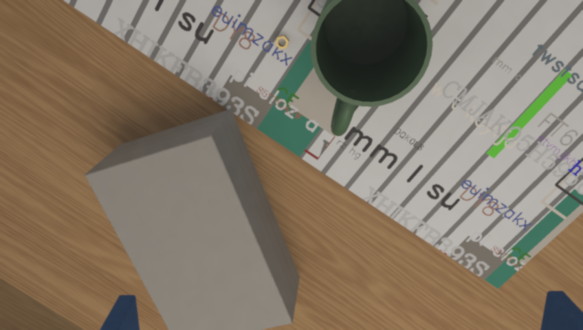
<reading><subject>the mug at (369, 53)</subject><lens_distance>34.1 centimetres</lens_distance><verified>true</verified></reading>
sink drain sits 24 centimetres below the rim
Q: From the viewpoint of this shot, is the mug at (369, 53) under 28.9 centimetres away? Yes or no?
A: no
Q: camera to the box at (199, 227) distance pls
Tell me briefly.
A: 34.6 centimetres.
